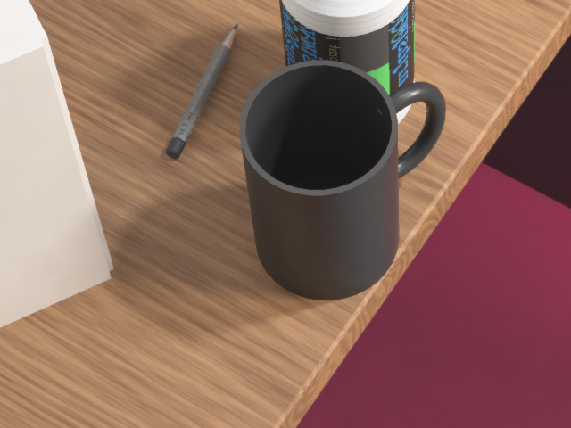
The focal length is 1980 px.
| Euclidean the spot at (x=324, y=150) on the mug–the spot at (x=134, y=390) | 16 cm |
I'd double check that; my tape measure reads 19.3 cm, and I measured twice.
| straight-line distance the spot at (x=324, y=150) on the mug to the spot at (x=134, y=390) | 19.3 cm |
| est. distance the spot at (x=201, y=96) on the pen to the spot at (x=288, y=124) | 11.2 cm |
